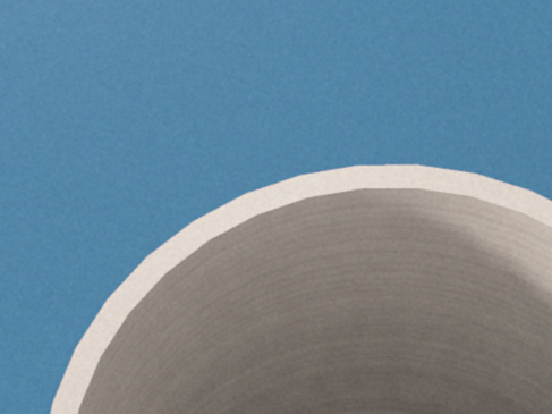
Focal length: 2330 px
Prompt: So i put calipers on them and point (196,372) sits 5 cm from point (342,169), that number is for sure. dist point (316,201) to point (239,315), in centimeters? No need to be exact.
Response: 3

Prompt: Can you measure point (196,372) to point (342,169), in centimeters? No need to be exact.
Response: 5

